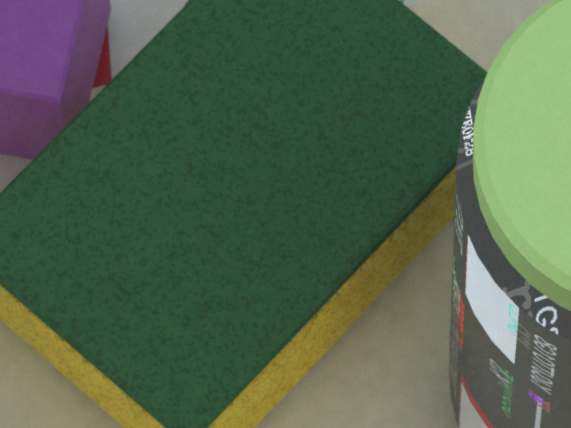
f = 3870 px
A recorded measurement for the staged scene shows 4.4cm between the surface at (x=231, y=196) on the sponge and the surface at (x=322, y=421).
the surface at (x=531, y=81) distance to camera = 55.6cm.
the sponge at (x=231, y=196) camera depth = 64.2cm.
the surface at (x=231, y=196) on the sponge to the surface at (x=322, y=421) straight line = 4.4cm.
